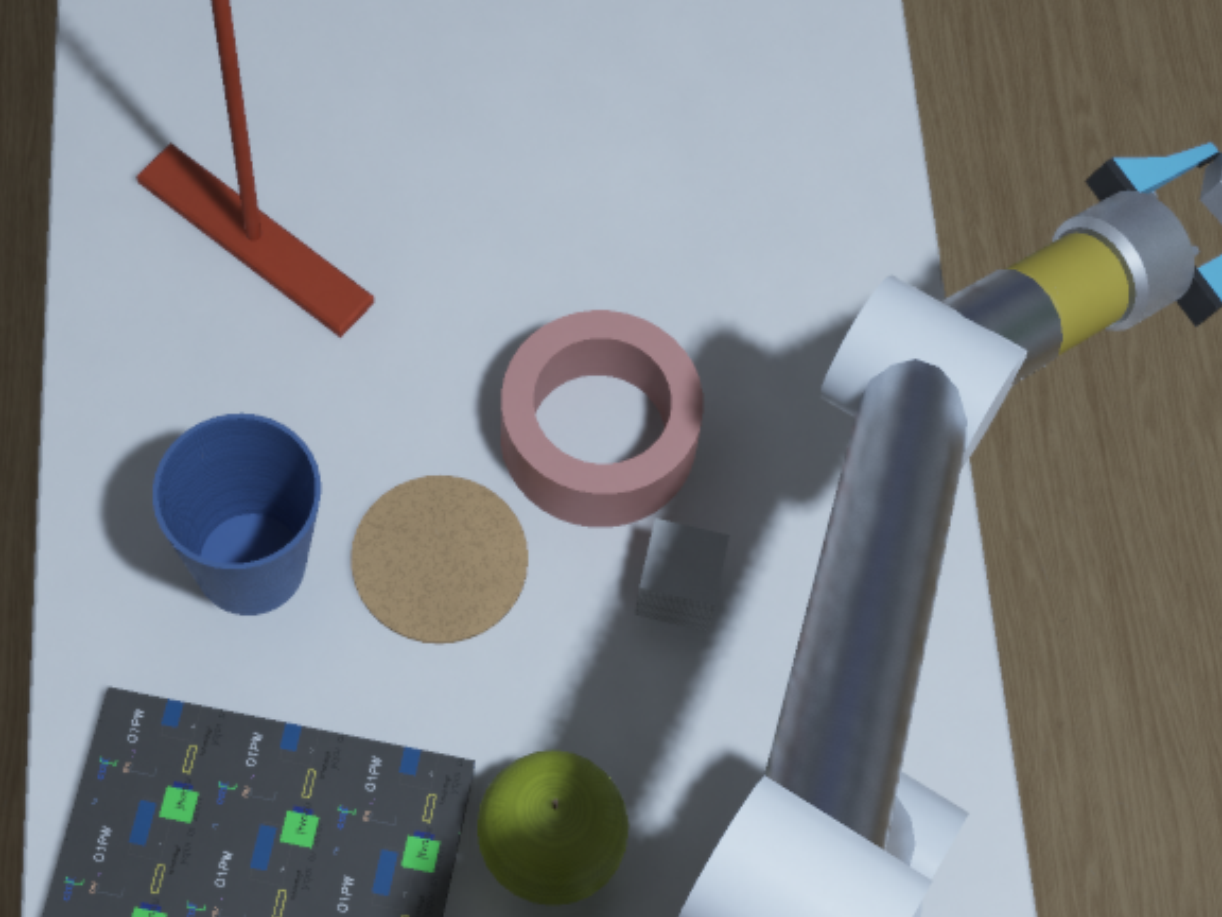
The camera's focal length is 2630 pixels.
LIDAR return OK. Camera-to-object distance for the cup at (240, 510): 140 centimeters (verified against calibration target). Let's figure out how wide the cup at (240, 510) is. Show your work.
Distance = 140.0 cm (from the question)
Edges: (155, 514), (317, 514)
Size in pixels = 317 − 155 = 162 px
Actual size = distance × size in pixels ÷ focal length = 140.0 × 162 ÷ 2630 = 8.6 cm
